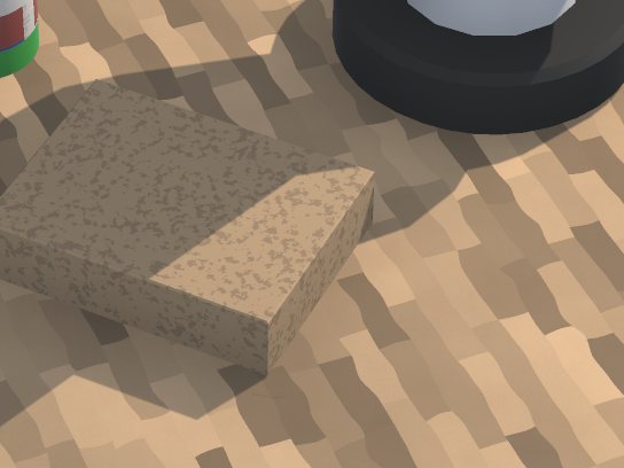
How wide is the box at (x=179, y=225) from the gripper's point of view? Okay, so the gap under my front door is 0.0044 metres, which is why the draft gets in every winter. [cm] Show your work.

Distance from the camera ≈ 131.1 cm
Edges: (24, 166), (333, 278)
Apparent size = sqrt((333 - 24)^2 + (278 - 166)^2) = 329 px
Focal length ≈ 3170 px
Actual size = distance from the camera * apparent size / focal length = 131.1 * 329 / 3170 = 13.6 cm
